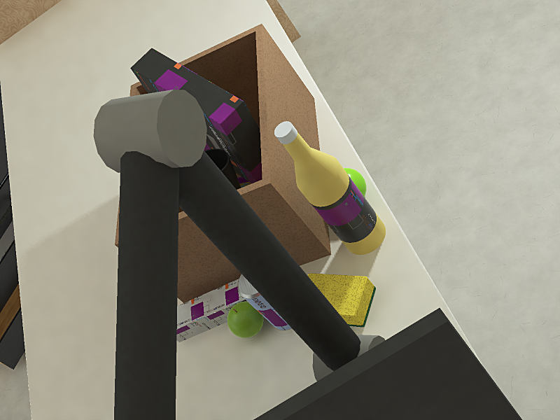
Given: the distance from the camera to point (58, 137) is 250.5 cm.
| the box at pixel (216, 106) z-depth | 163.9 cm. |
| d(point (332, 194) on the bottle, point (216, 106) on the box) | 30 cm. |
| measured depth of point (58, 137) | 250.5 cm. |
